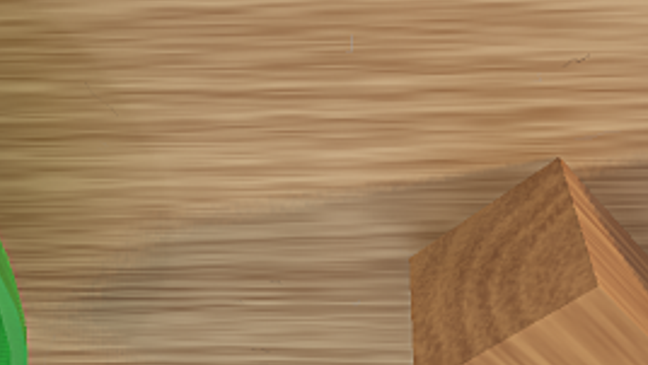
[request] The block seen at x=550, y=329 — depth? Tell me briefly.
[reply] The distance between the lens and the block seen at x=550, y=329 is 133mm.
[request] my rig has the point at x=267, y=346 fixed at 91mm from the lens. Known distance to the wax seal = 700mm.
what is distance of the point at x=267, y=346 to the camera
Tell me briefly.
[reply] The point at x=267, y=346 has a depth from the camera of 91mm.
